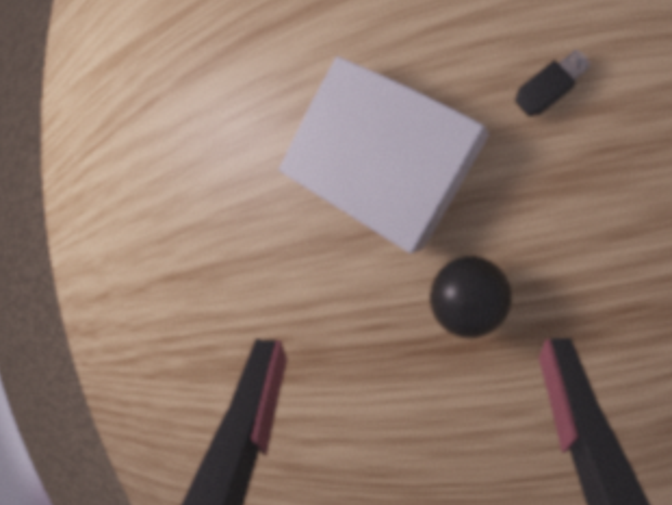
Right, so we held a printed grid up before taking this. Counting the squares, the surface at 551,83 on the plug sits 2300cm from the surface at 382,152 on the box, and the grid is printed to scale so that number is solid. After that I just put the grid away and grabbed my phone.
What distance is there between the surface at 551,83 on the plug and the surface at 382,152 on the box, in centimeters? That 2300cm doesn't fit this picture. I'd estimate 9.7cm.
